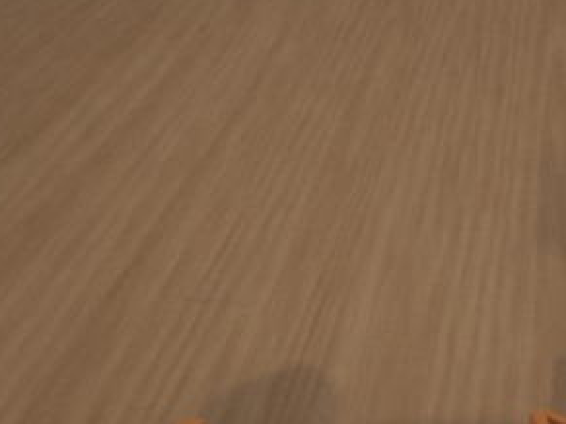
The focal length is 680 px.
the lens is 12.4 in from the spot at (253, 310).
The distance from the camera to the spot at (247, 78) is 18 in.
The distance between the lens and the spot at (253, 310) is 12.4 in.
